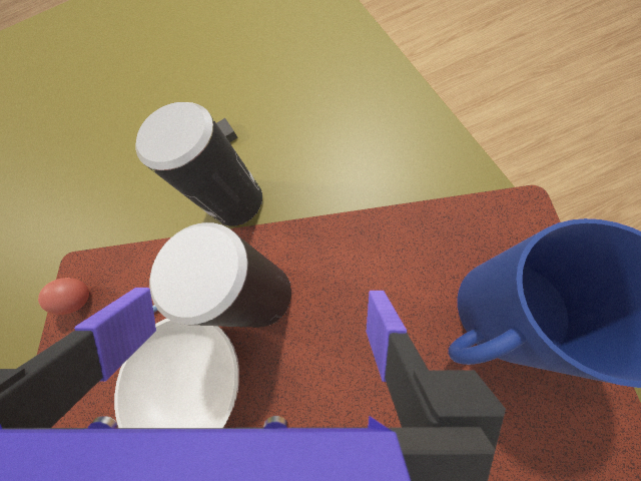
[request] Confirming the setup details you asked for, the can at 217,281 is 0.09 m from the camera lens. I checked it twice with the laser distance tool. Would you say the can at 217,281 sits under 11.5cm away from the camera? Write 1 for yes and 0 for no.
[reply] 1
